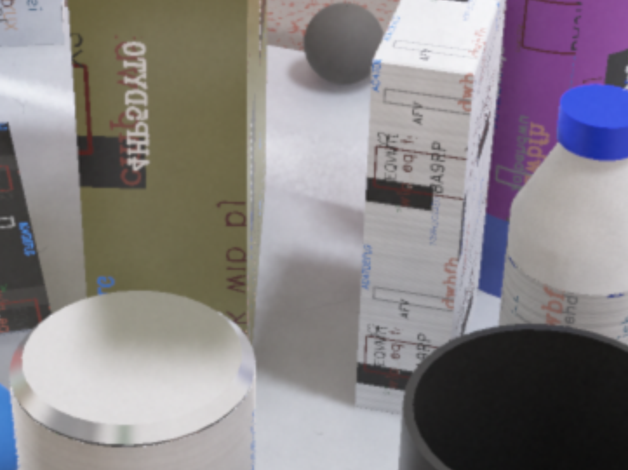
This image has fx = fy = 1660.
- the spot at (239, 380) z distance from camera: 49.8 centimeters
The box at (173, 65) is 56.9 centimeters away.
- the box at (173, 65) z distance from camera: 56.9 centimeters
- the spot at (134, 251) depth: 61.2 centimeters
